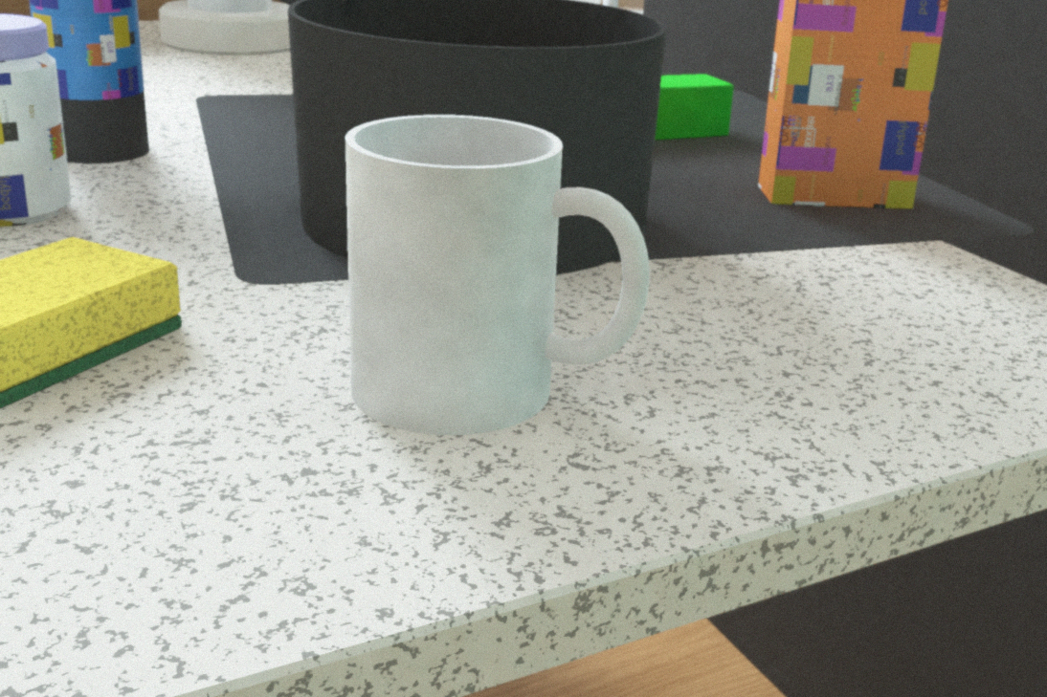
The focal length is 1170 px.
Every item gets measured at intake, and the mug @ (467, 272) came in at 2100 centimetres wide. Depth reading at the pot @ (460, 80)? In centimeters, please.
Around 54.1 centimetres.

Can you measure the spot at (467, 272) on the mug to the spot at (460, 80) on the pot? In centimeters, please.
Around 16.4 centimetres.

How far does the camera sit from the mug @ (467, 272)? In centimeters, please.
Around 40.8 centimetres.

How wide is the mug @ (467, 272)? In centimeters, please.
That 2100 centimetres doesn't fit this picture. I'd estimate 10.9 centimetres.

